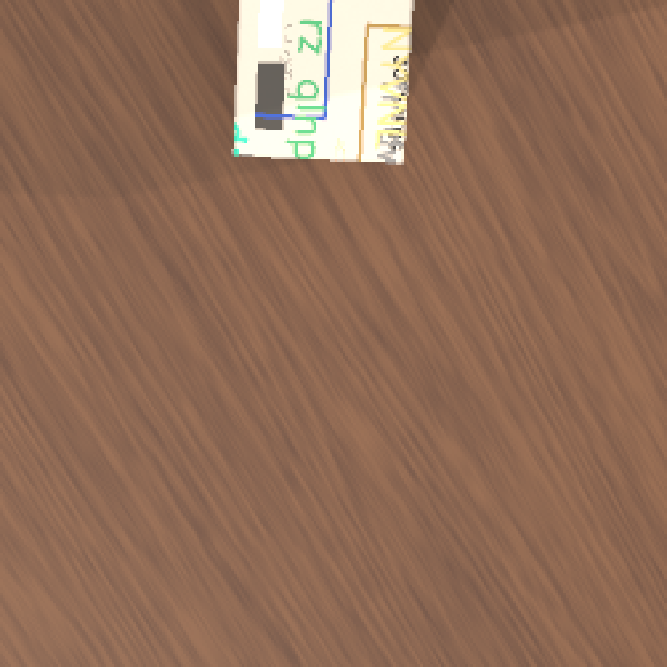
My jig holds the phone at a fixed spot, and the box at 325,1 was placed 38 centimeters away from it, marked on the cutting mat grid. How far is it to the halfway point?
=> 19 centimeters
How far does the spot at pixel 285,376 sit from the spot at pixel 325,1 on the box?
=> around 12.6 centimeters
